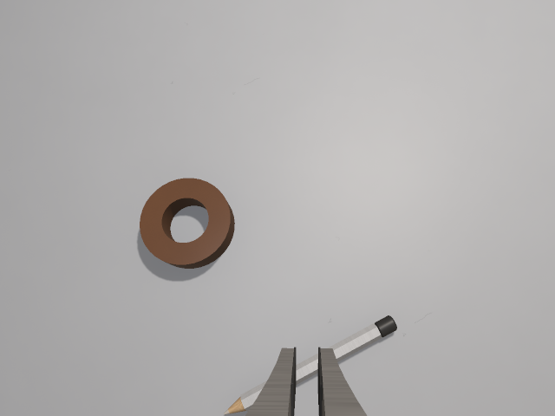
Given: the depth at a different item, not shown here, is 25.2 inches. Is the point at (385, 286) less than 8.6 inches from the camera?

No.

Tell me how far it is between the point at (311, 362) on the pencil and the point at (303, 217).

I get 4 inches.

